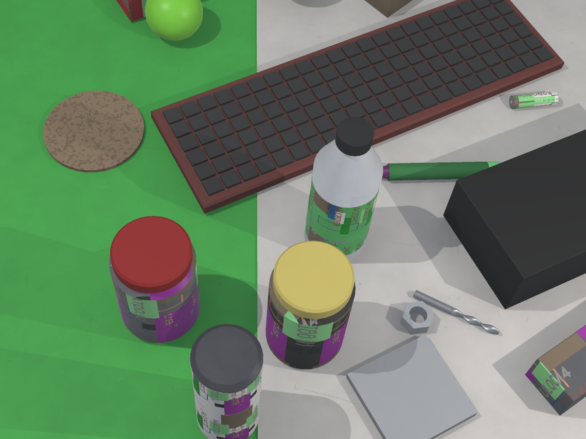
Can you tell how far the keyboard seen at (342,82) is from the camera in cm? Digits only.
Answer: 92
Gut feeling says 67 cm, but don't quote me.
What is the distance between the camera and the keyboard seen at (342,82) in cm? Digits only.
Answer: 92
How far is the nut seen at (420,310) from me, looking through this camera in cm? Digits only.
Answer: 79.8
